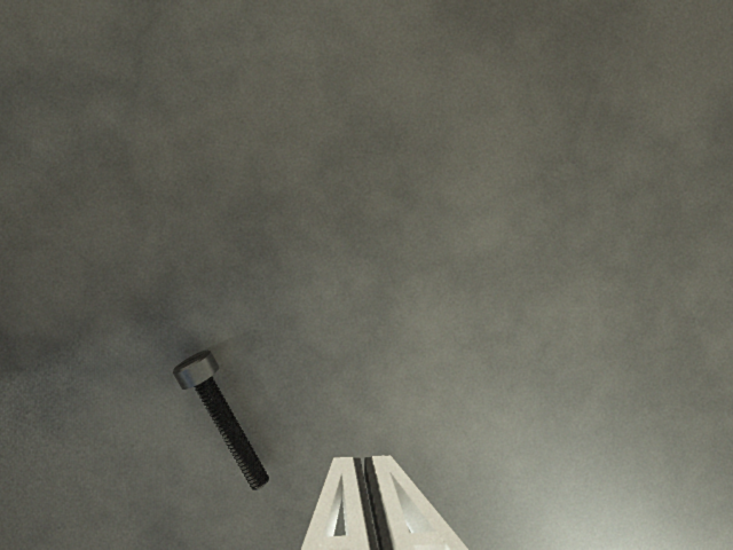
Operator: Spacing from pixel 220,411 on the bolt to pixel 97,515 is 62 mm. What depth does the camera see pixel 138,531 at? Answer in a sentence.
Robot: Relative to the camera, pixel 138,531 sits at a depth of 149 mm.
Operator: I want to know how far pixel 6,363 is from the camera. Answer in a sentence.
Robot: The range from the camera to pixel 6,363 is 134 mm.
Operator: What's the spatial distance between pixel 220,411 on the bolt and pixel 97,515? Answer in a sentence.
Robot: In the real scene, pixel 220,411 on the bolt and pixel 97,515 are separated by 62 mm, point to point.
